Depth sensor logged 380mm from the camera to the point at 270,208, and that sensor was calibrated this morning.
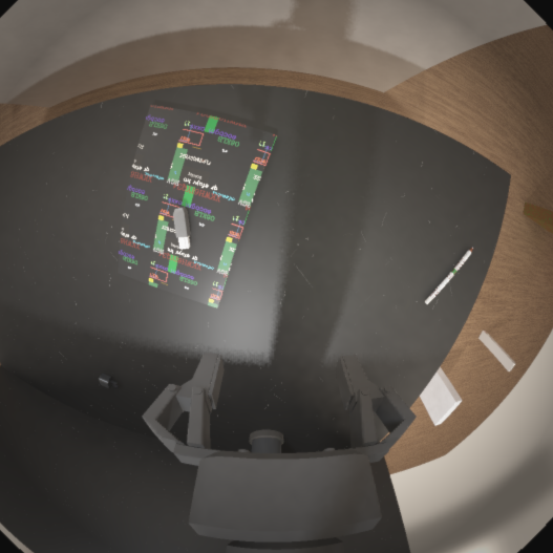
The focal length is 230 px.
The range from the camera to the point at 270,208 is 380mm.
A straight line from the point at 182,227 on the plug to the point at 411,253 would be 444mm long.
